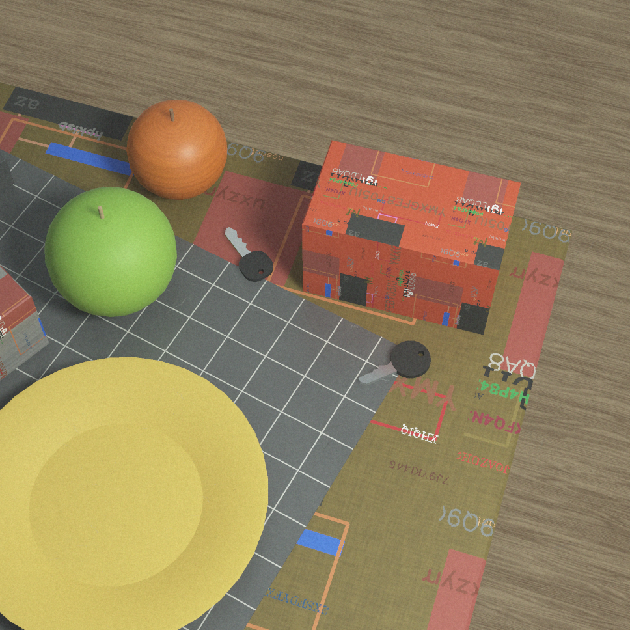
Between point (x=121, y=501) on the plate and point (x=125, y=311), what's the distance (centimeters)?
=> 11.7 cm.
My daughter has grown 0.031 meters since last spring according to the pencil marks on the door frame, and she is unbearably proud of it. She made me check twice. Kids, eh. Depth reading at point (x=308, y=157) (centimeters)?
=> 195.2 cm.
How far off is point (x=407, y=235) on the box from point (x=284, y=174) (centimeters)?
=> 15 cm.
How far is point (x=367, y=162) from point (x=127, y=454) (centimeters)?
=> 23 cm.
